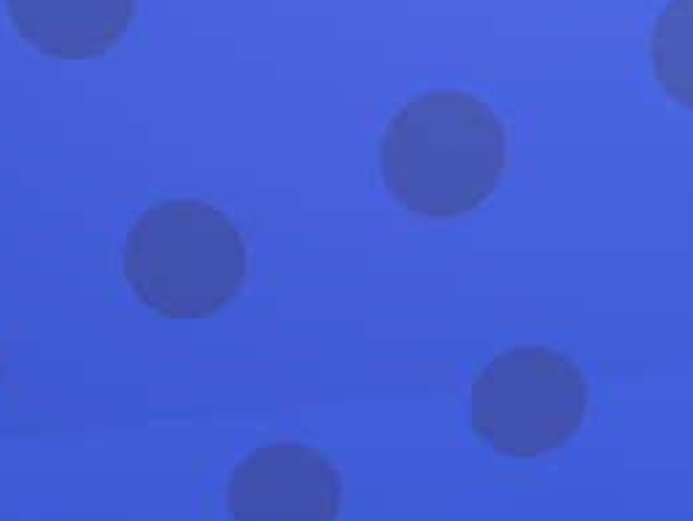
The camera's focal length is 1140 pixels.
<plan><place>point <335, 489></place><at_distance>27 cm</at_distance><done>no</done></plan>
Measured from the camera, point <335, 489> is 18 cm away.
